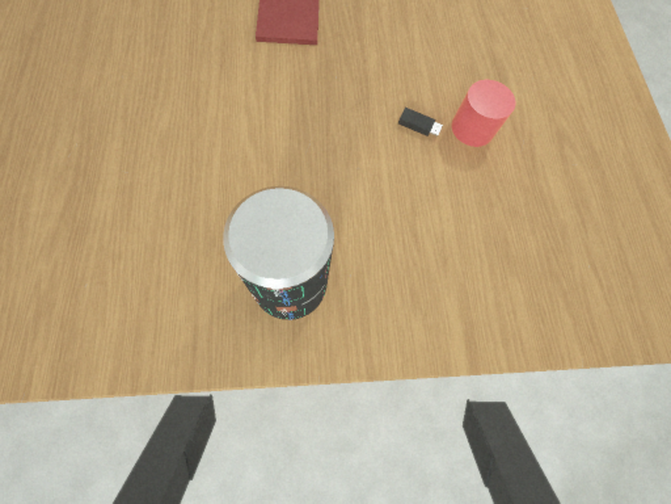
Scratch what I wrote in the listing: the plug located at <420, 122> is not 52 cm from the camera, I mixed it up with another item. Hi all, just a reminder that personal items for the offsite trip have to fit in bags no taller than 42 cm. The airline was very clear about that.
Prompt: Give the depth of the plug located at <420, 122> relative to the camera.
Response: That's 38.7 cm.

